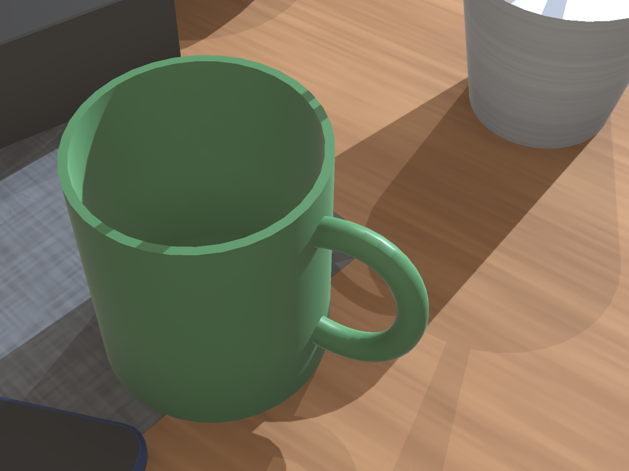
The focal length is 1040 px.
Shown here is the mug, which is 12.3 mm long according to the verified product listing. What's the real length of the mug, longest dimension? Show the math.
12.3 mm can't be right, so I'll go by the picture.
Distance from the camera ≈ 34.9 cm
Opposite edges: (160, 61), (294, 393)
Size in the image = √((294 − 160)² + (393 − 61)²) = 358 px
True size = distance from the camera × size in the image ÷ focal length = 34.9 × 358 ÷ 1040 = 12.0 cm
